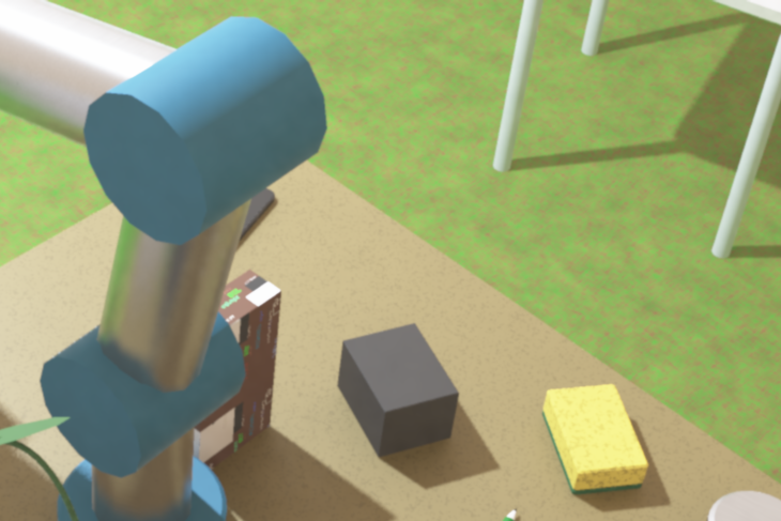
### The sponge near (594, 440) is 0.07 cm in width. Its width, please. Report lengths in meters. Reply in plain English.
That 0.07 cm doesn't fit this picture. I'd estimate 0.07 meters.

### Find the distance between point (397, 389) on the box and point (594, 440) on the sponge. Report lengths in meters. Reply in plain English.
Estimated: 0.18 meters.

